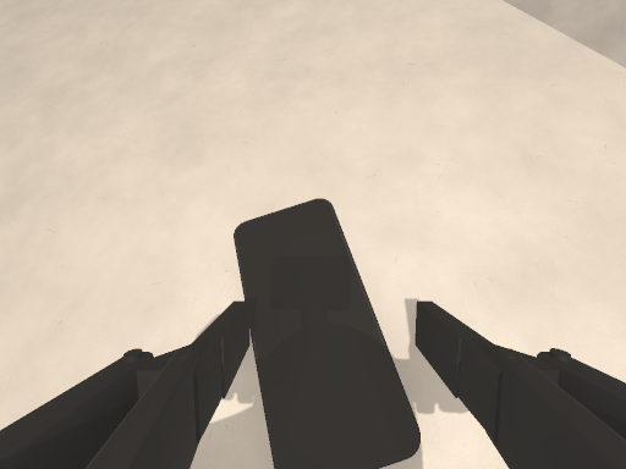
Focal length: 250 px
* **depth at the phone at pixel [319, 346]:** 12.9 centimetres.
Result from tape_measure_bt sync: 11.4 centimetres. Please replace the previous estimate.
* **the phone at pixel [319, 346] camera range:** 11.4 centimetres.
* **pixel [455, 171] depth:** 15.1 centimetres.
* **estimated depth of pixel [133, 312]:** 13.8 centimetres.
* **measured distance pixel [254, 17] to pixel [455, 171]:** 24.6 centimetres.
